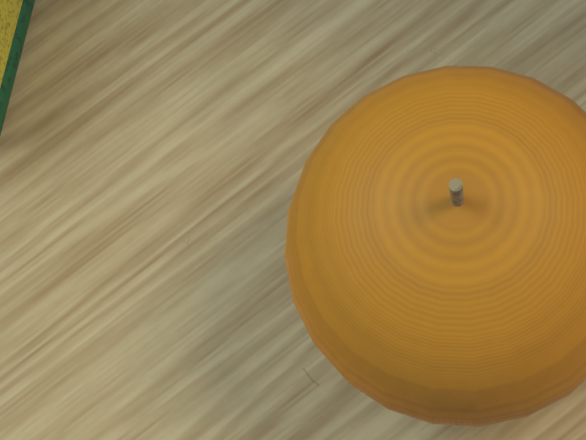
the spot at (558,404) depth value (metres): 0.299
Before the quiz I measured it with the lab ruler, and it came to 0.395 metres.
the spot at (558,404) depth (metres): 0.395
